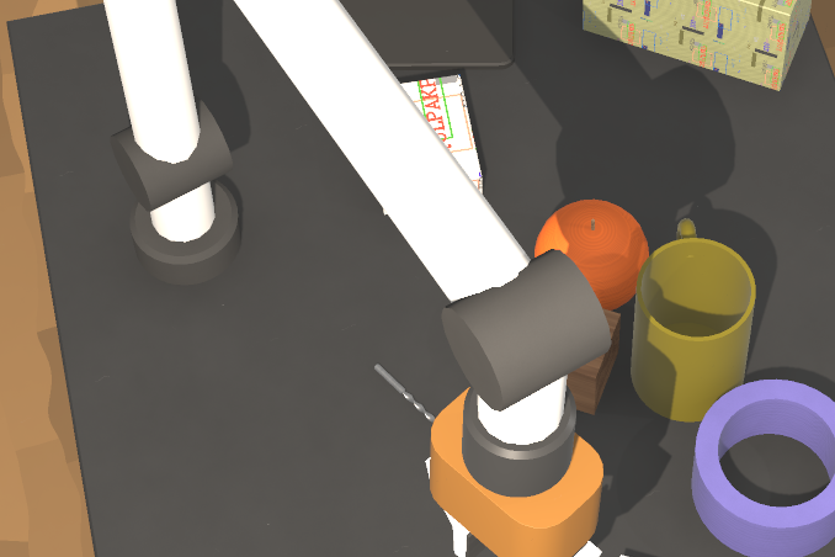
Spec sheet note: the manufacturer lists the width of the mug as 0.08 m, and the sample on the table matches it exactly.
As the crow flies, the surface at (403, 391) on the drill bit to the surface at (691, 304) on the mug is 0.22 m.
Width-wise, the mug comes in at 0.08 m.
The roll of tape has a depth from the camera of 1.92 m.
